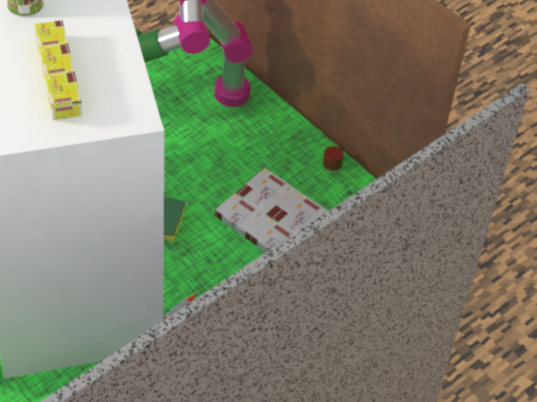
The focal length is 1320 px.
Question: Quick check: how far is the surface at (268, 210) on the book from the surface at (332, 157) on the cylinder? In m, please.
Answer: about 0.21 m

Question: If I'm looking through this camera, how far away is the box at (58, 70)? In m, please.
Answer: about 2.2 m

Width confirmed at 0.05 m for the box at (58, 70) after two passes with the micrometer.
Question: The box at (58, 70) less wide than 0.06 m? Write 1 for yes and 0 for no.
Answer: 1

